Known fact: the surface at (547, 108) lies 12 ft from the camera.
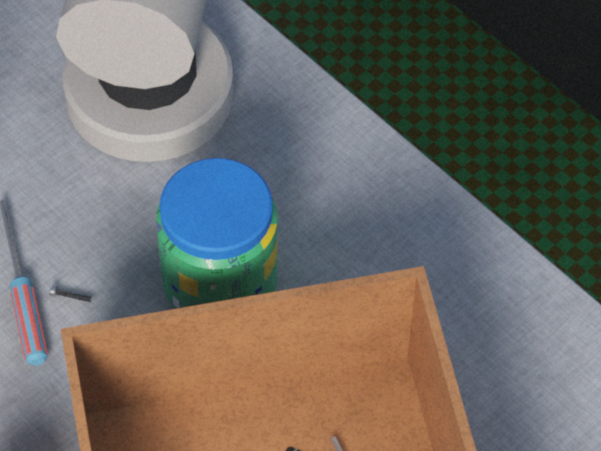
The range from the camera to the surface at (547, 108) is 12 ft.
